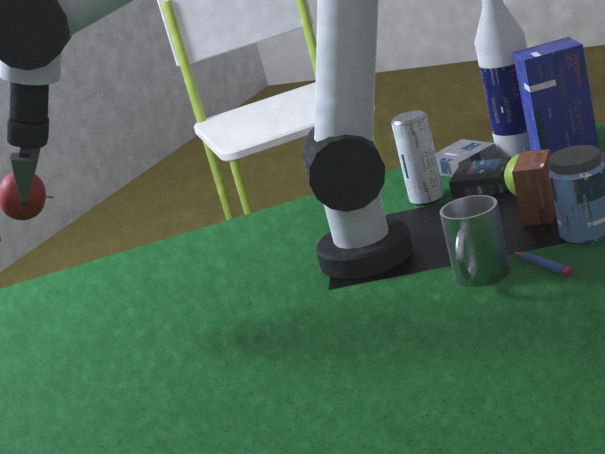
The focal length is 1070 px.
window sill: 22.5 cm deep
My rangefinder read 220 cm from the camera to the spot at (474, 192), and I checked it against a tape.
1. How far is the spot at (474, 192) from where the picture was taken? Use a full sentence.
The spot at (474, 192) has a depth from the camera of 220 cm.
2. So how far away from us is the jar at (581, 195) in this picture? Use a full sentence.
Along the camera's viewing axis, the jar at (581, 195) is 182.8 cm out.
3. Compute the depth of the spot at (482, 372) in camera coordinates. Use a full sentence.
Measured from the camera, the spot at (482, 372) is 157.2 cm away.
